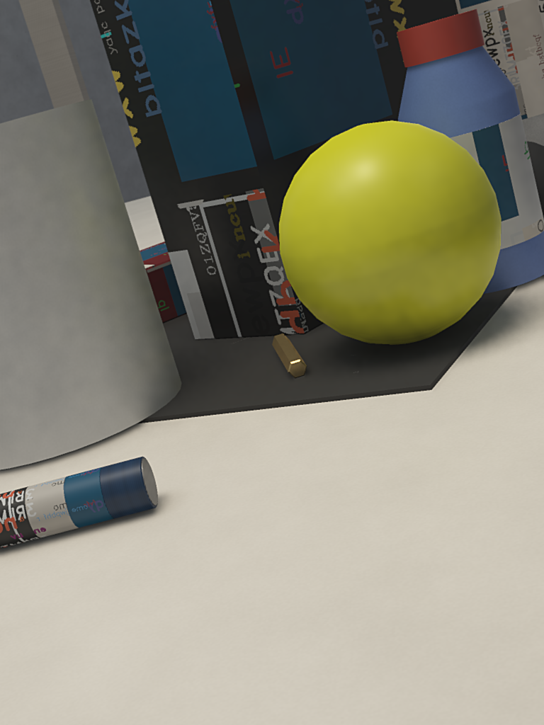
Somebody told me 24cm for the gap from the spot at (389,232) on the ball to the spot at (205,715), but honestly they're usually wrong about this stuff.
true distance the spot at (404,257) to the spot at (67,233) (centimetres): 11
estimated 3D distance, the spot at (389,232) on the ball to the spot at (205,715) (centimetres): 18
